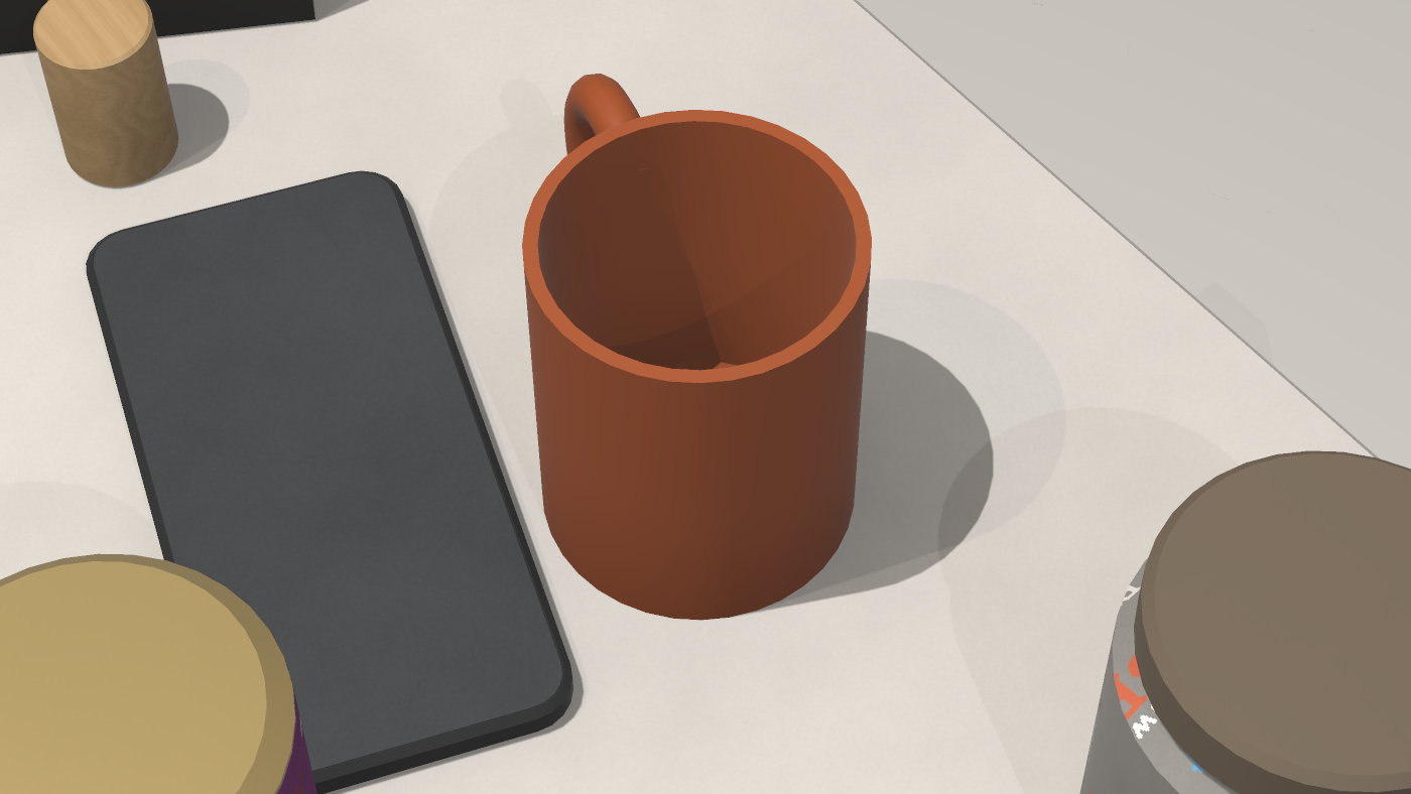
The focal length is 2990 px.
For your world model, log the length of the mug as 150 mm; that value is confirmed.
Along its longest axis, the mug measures 150 mm.
